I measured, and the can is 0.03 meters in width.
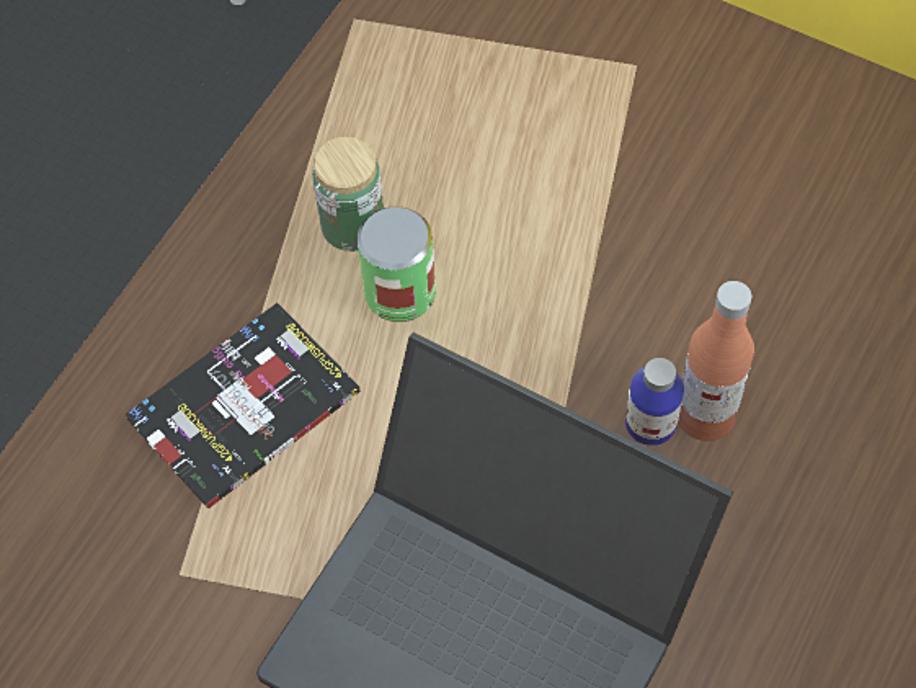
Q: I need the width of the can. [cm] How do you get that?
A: Real size = 3.0 cm, as given
There's nothing to calculate: the width is 3.0 cm.
